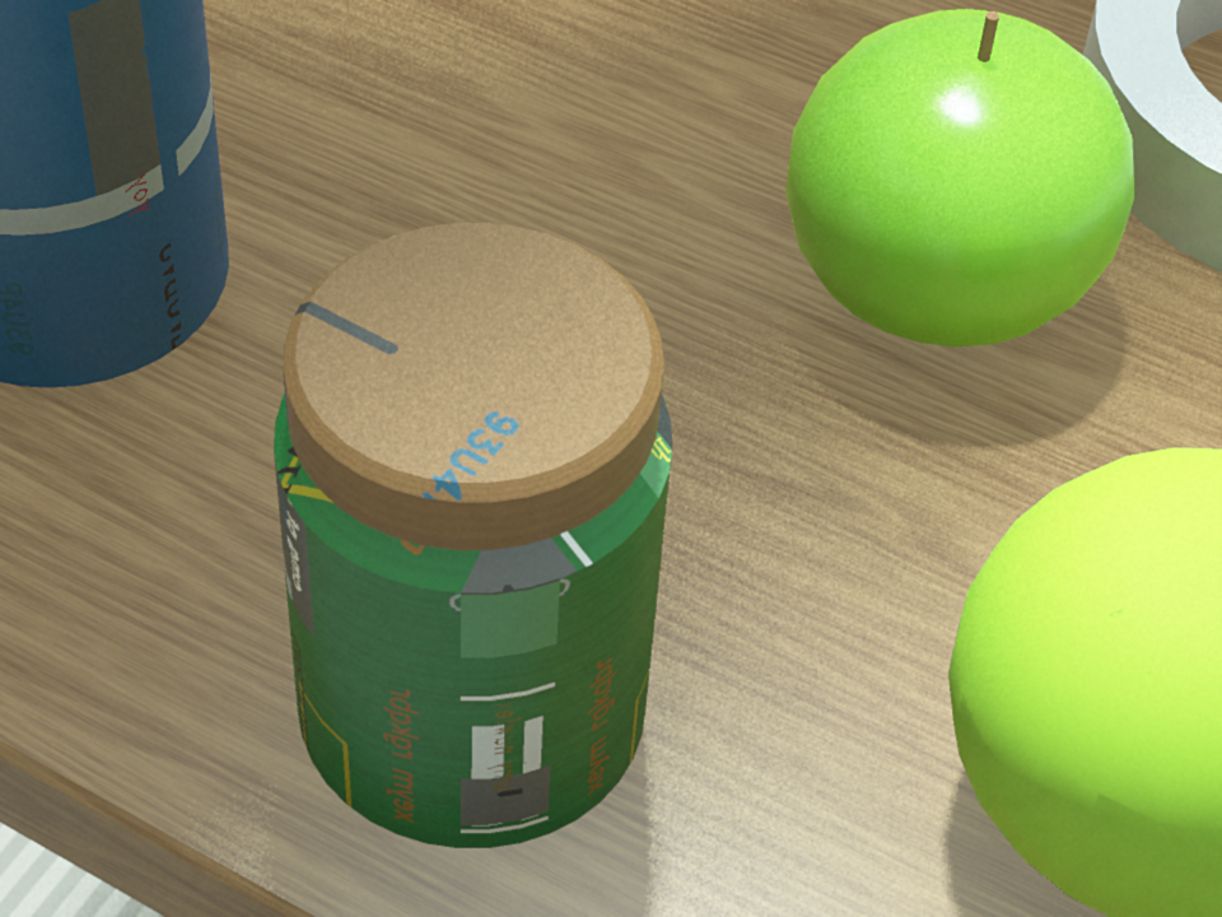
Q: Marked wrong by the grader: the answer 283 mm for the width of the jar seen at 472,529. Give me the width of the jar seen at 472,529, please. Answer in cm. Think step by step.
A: Distance: about 37.1 cm
Opposite edges: (281, 515), (661, 554)
Size in the image = sqrt((661 - 281)^2 + (554 - 515)^2) = 382 px
Focal length: about 2400 px
True size = distance * size in the image / focal length = 37.1 * 382 / 2400 = 5.9 cm
